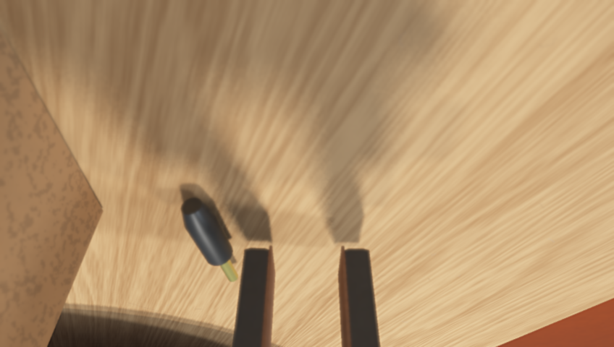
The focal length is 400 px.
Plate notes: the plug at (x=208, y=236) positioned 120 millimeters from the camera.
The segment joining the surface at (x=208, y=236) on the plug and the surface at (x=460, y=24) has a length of 86 millimeters.
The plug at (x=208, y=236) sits 120 millimeters from the camera.
